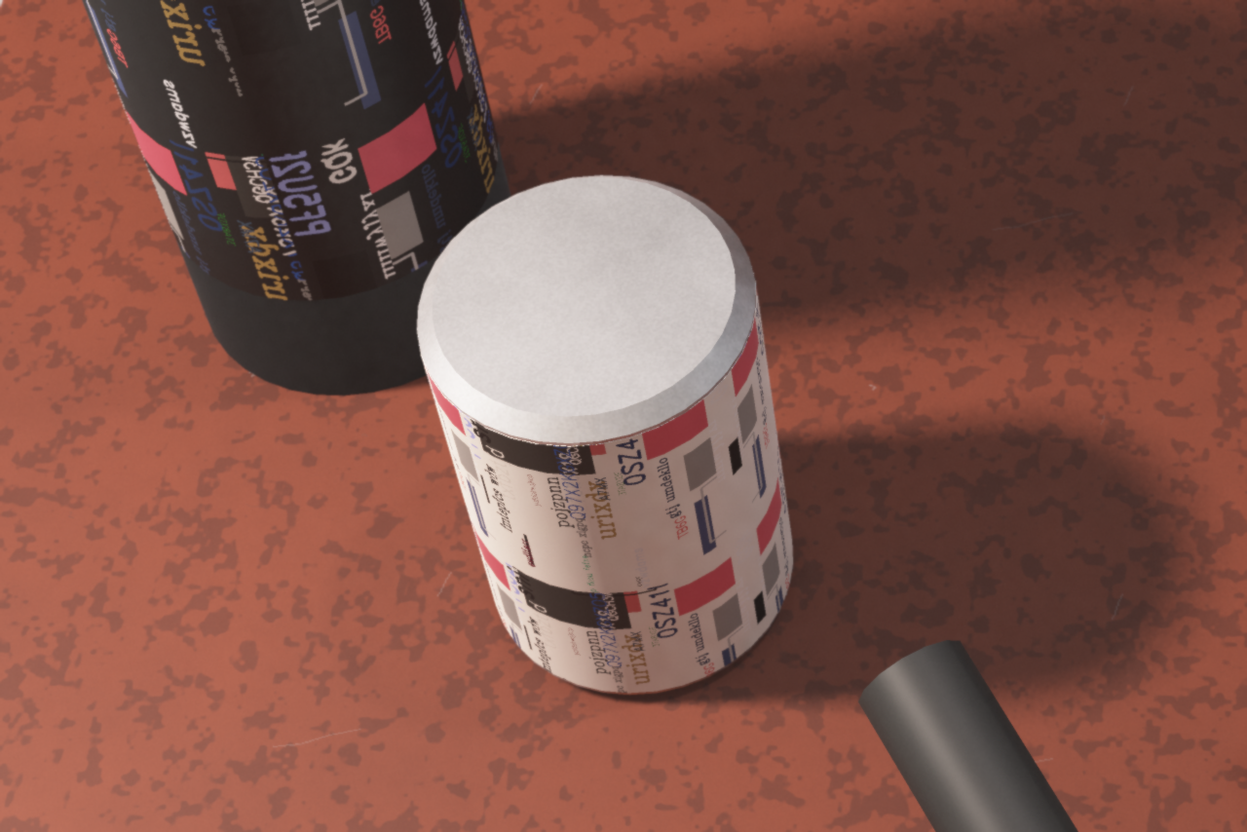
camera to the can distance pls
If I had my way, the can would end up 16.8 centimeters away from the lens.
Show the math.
Actual size ≈ 7.2 cm
Edges: (453, 462), (773, 409)
Apparent size = √((773 - 453)² + (462 - 409)²) = 324 px
Focal length ≈ 2830 px
Depth = focal length × actual size / apparent size = 2830 × 7.2 / 324 = 62.9 cm
